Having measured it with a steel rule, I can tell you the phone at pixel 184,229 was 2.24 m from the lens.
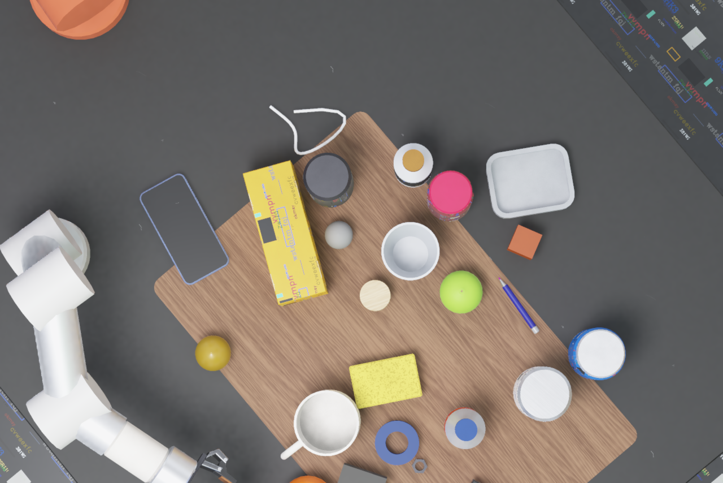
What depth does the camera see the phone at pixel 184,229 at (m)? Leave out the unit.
2.24
